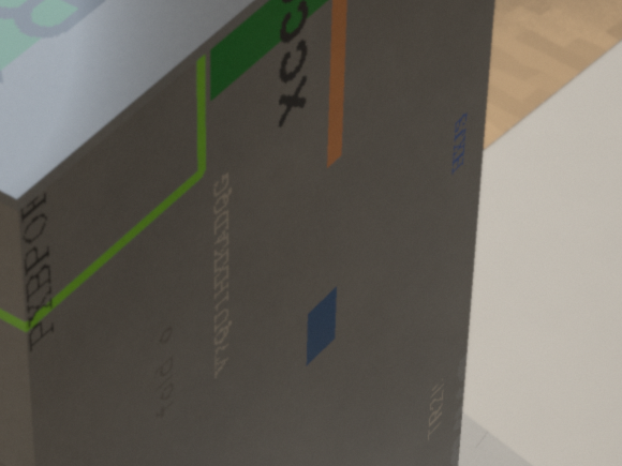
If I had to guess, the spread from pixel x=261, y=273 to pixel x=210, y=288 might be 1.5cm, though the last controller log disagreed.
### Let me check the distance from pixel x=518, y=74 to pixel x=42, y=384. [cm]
About 70 centimetres.

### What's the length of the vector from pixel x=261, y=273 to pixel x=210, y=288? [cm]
About 1.2 centimetres.

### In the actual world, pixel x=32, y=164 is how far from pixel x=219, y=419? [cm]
About 7.1 centimetres.

